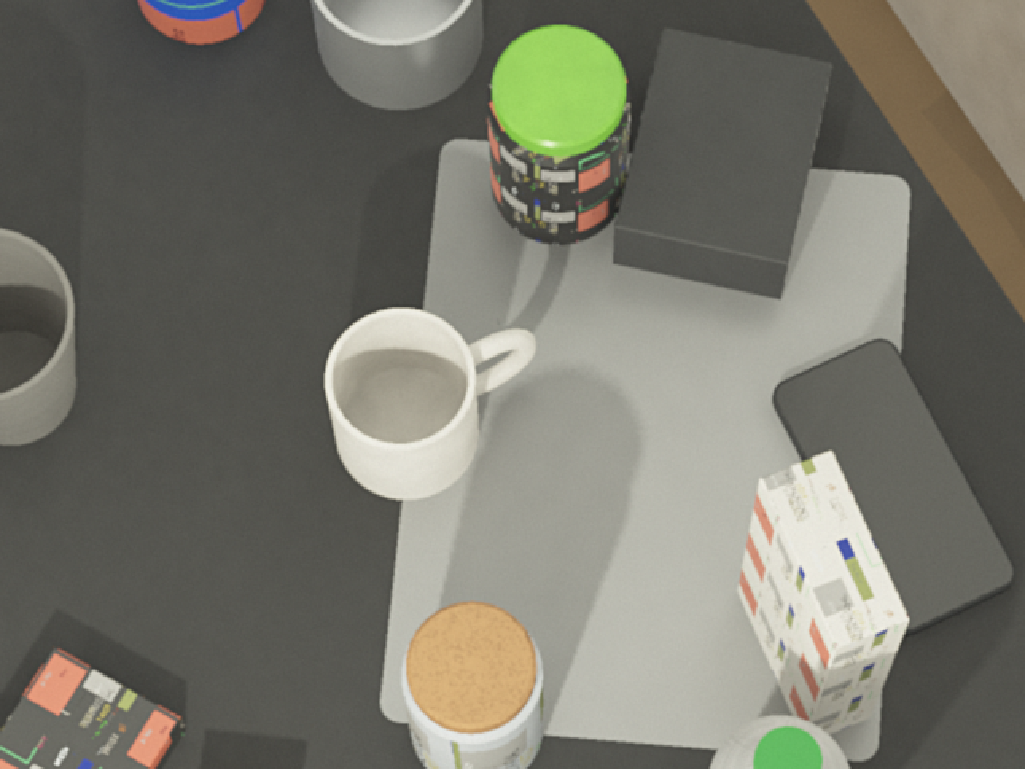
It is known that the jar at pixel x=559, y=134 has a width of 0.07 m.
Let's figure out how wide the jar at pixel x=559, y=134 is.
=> It's 0.07 m.
